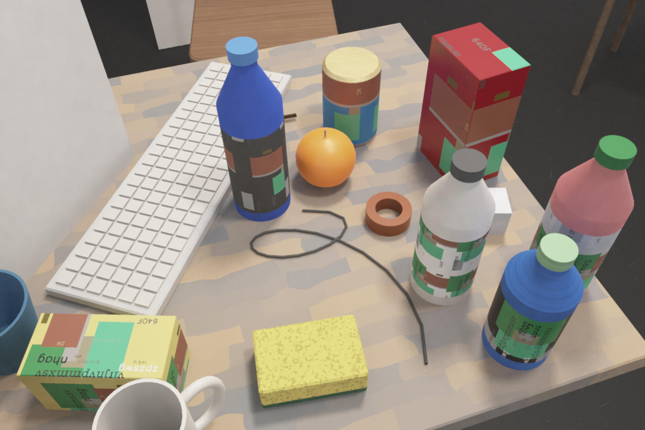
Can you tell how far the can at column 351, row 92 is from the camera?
Approx. 27.9 inches

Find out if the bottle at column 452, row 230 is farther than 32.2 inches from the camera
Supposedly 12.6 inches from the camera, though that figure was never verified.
No

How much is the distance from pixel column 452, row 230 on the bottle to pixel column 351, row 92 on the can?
Approx. 10.2 inches

